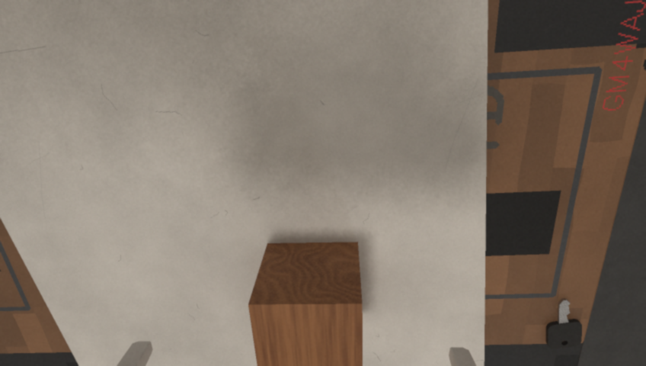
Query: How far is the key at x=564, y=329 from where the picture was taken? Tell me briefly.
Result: Approximately 25.6 cm.
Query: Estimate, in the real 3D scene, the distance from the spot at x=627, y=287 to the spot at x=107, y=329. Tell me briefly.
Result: 116.9 cm or so.
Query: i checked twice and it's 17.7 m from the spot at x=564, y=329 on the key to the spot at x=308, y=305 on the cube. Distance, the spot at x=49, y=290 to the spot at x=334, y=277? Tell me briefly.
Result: My estimate is 19.5 cm.
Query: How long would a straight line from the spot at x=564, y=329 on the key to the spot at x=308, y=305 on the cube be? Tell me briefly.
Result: About 17.7 cm, going by the photo. Is 17.7 m a typo?
